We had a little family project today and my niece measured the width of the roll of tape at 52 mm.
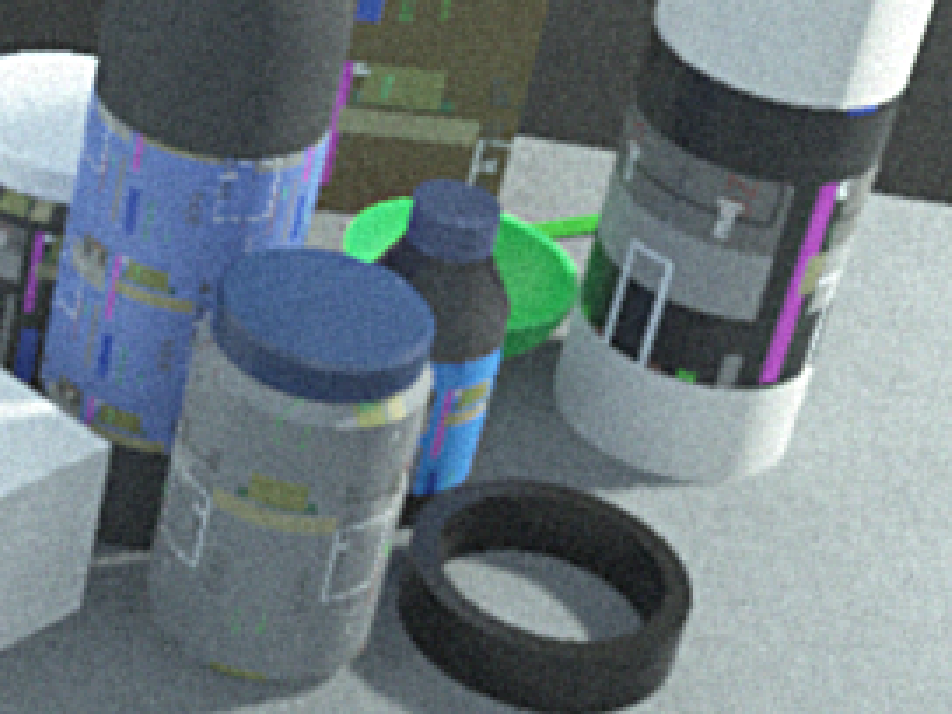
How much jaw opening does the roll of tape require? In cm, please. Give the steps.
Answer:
Real size ≈ 5.2 cm (given)
Answer: 5.2 cm
